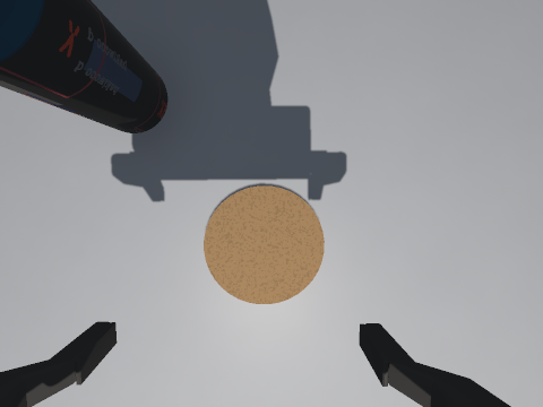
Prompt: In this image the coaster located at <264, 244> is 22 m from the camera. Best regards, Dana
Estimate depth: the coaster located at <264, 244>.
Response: Roughly 22.5 cm. The 22 m figure must have the wrong number or unit.

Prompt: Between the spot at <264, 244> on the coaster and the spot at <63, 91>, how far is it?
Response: approx. 15.8 cm

